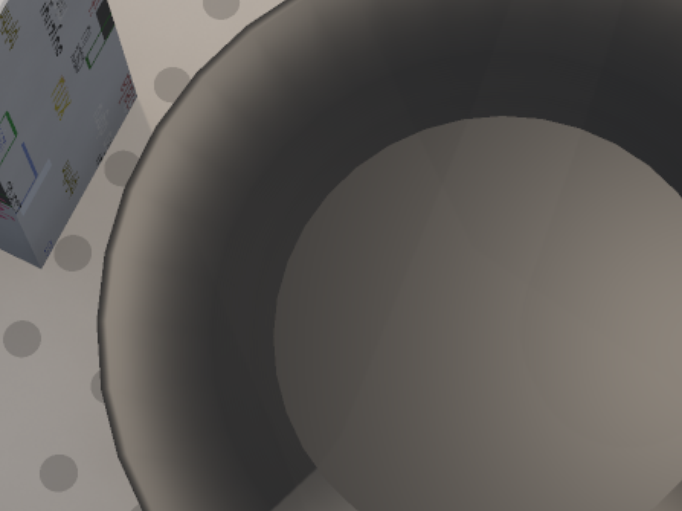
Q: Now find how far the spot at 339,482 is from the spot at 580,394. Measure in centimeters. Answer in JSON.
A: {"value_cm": 7.4}
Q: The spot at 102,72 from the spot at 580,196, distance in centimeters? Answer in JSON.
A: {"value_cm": 14.5}
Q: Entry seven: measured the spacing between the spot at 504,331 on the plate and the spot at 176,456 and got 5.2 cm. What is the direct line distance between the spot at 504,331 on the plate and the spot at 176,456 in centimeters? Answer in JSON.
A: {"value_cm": 5.2}
